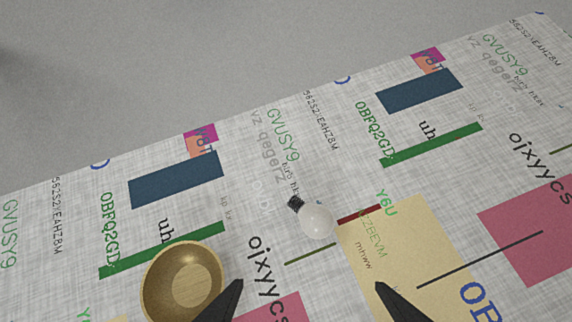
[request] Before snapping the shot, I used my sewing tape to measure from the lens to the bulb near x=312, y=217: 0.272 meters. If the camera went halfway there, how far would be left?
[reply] 0.136 meters
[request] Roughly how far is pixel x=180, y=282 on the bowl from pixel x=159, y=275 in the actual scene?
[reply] about 0.022 meters
